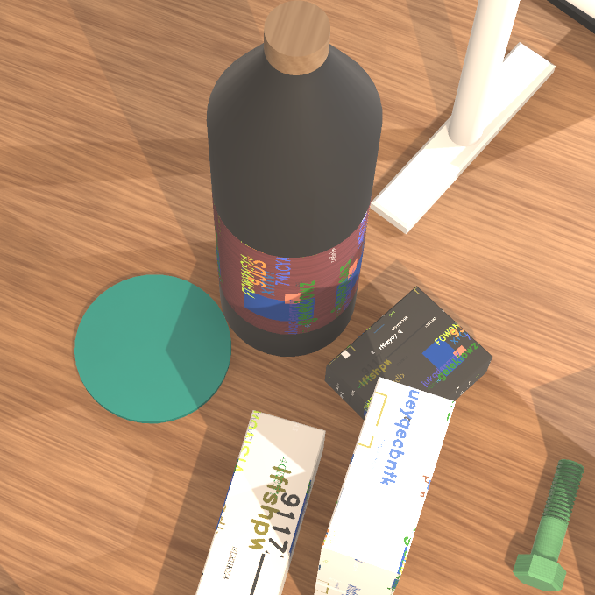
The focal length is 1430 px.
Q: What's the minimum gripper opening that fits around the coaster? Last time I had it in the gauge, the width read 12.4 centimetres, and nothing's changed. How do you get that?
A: True size = 12.4 cm, as given
There's nothing to calculate: the width is 12.4 cm.
